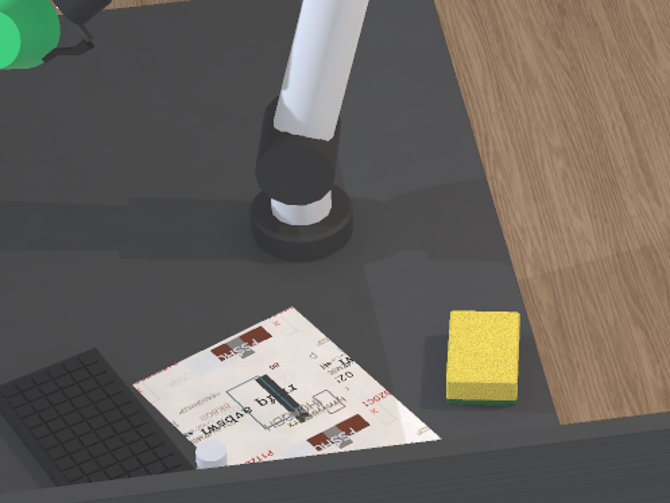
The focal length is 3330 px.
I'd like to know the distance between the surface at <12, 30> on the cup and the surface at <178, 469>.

1.7 ft

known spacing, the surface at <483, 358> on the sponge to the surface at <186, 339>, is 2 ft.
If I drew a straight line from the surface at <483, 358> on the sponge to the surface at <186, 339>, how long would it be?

2 ft

